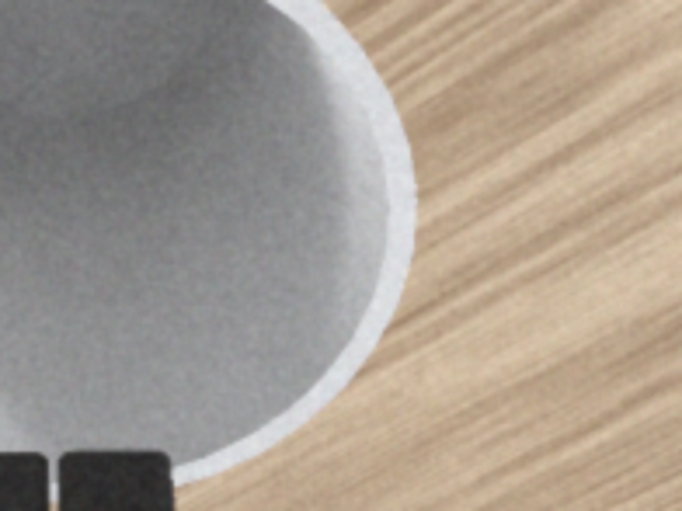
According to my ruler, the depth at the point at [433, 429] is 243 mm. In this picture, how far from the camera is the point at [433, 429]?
243 mm
